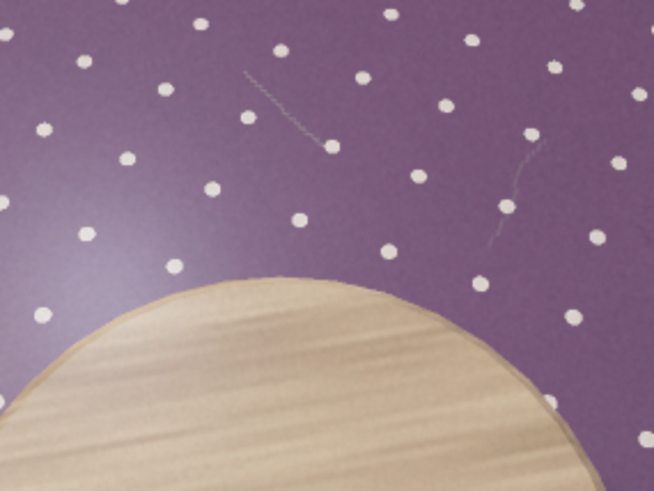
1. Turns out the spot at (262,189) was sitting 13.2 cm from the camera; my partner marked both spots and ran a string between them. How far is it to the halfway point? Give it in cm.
6.6 centimeters
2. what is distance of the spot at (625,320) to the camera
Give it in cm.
12.6 centimeters
